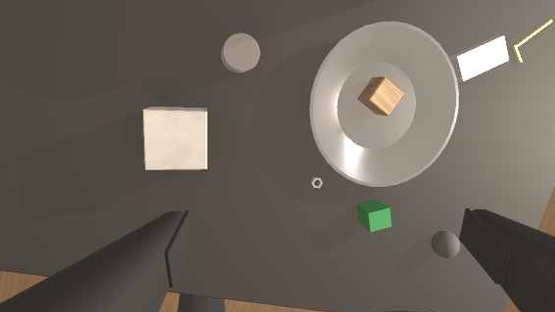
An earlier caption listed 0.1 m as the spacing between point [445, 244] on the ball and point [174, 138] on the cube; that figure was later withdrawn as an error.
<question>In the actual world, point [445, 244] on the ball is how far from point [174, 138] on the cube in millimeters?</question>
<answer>284</answer>
